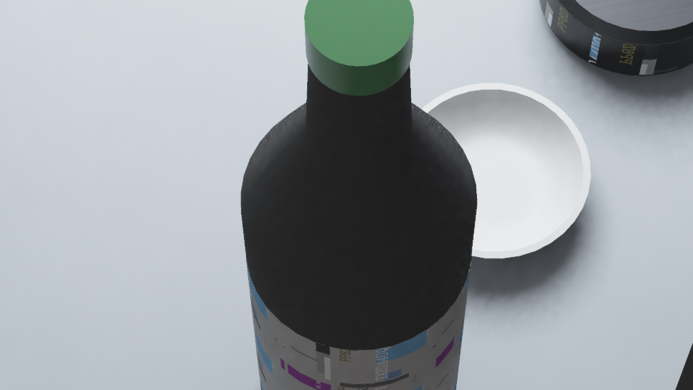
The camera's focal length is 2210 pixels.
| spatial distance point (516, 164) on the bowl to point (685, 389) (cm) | 21 |
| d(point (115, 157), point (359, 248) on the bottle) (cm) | 27 |
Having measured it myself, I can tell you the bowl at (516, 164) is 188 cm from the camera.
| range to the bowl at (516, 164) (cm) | 188 |
